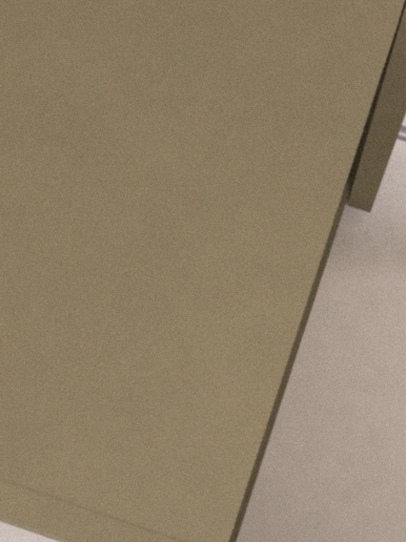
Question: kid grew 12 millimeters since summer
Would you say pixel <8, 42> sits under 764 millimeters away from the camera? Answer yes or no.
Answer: Yes

